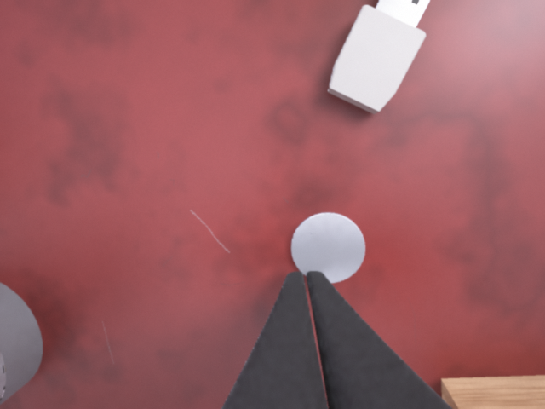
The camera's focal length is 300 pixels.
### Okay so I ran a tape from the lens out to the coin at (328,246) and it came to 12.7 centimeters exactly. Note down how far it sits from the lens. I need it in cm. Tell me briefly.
It's 12.7 centimeters.

